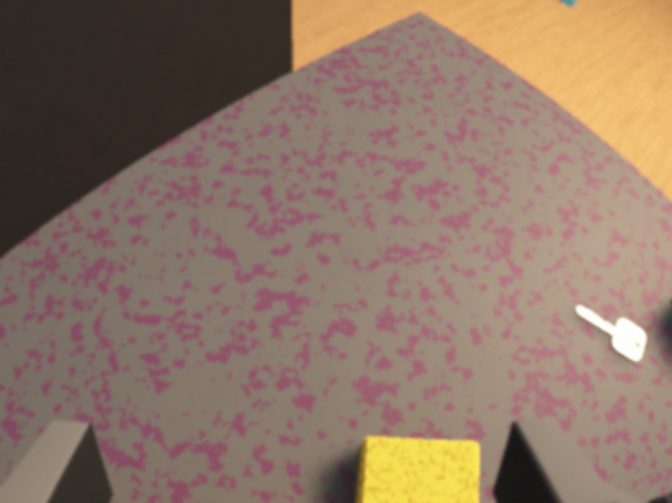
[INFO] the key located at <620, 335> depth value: 11.3 inches
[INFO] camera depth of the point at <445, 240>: 12.5 inches
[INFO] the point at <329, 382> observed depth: 10.5 inches
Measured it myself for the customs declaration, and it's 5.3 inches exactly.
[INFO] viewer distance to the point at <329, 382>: 5.3 inches
